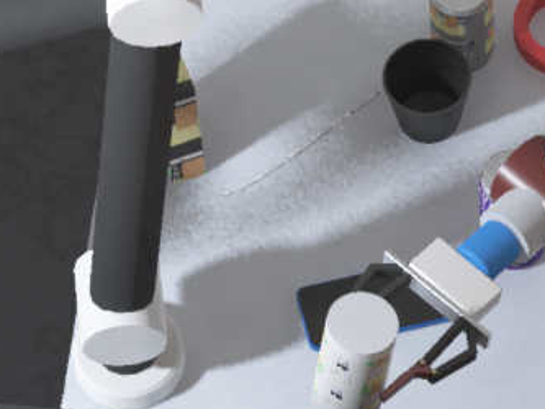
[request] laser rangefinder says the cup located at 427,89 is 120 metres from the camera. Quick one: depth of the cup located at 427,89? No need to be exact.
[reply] About 5.5 metres, going by the photo. Is 120 metres a typo?
